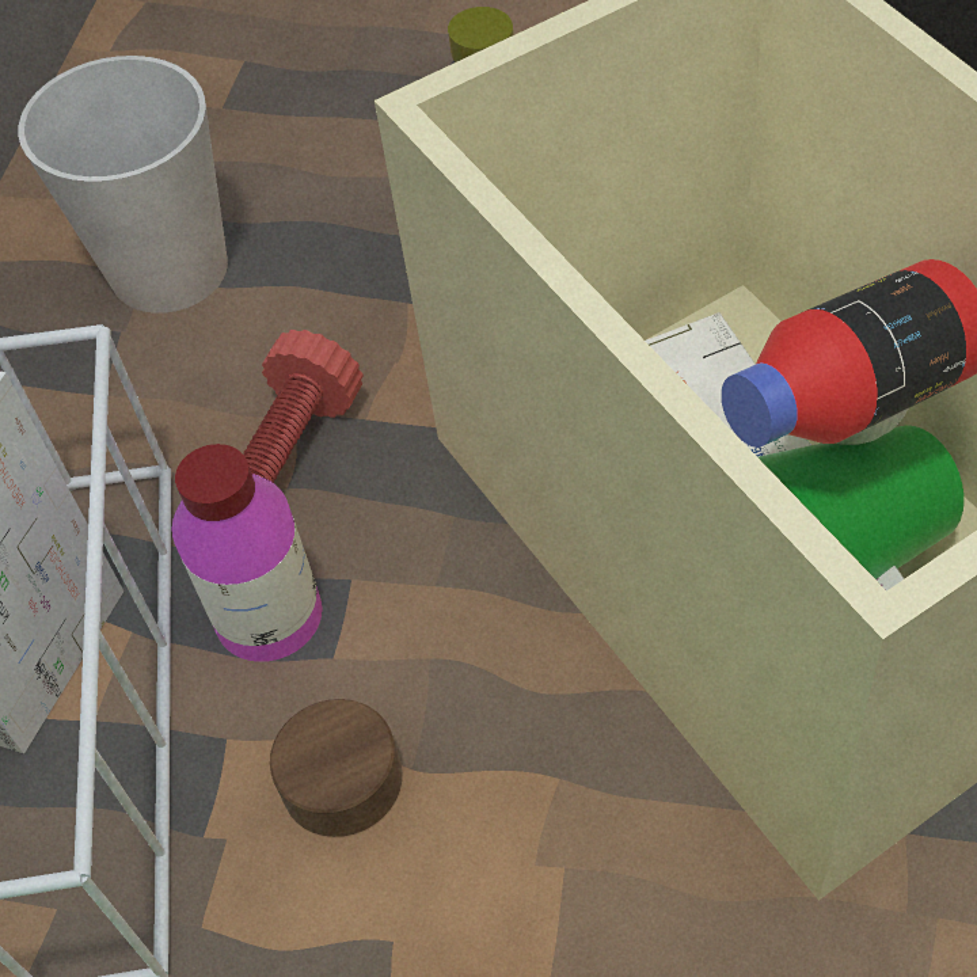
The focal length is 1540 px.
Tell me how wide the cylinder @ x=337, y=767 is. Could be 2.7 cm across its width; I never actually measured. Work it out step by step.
Distance from the camera ≈ 65.0 cm
Edges: (279, 793), (394, 742)
Apparent span = √((394 − 279)² + (793 − 742)²) = 126 px
Actual span = distance from the camera × apparent span ÷ focal length = 65.0 × 126 ÷ 1540 = 5.3 cm
